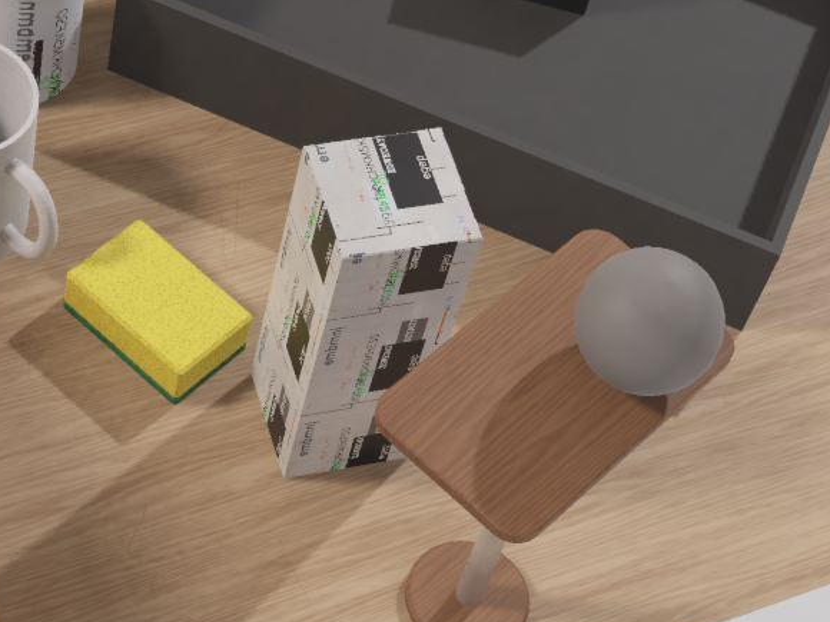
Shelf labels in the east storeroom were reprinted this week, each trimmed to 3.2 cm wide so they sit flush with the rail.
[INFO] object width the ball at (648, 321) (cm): 6.5
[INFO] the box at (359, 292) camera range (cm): 123.9
